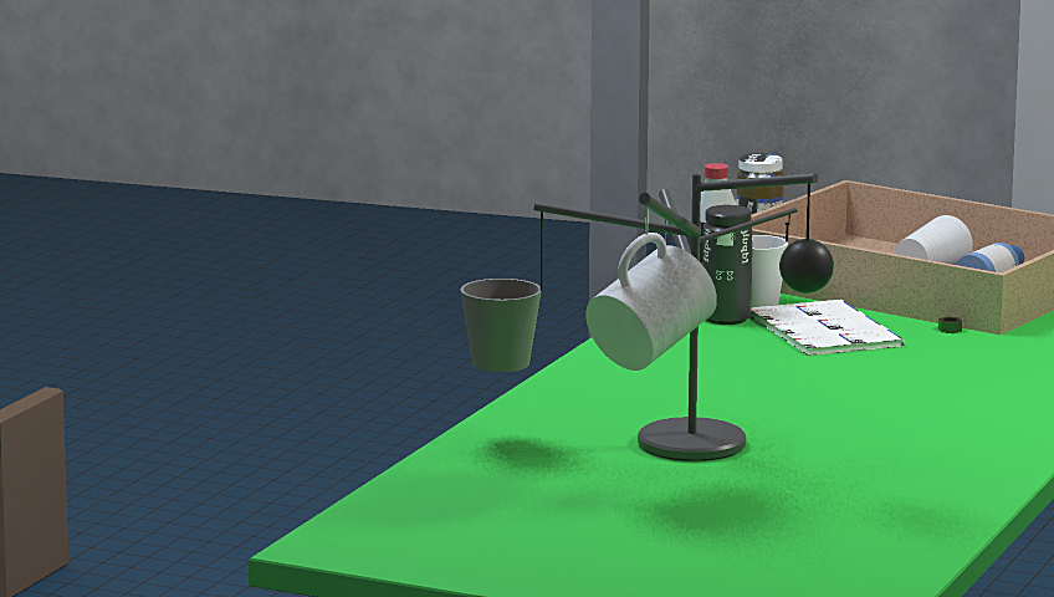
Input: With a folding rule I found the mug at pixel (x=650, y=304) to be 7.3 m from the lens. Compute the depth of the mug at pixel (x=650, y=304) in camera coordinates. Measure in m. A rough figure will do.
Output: 7.3 m
